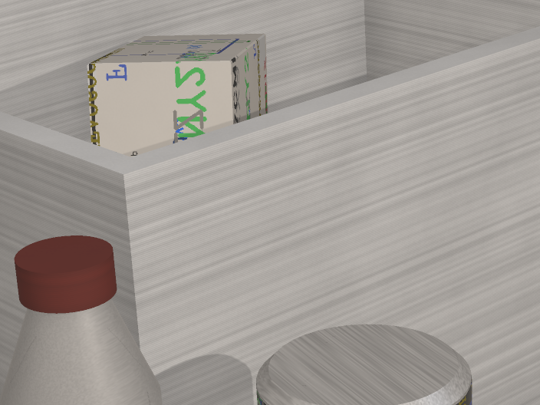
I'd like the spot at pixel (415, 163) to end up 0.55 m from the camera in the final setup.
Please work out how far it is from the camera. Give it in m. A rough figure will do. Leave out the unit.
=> 0.63
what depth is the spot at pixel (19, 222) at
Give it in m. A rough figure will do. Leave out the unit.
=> 0.59
